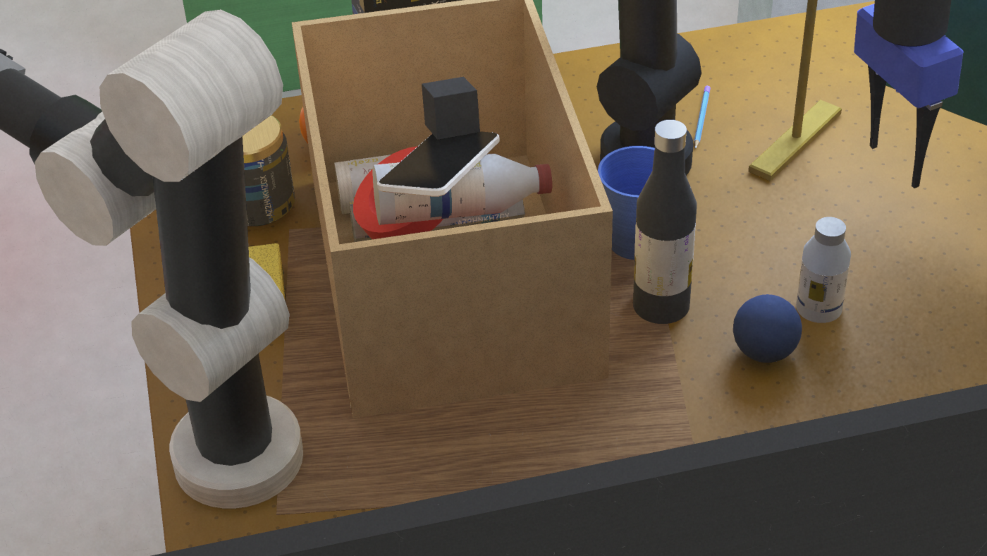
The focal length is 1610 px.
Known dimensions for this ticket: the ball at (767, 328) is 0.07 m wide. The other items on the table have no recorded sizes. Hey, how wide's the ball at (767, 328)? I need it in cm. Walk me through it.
Actual span ≈ 7.0 cm (your figure)
So the width is 7.0 cm.
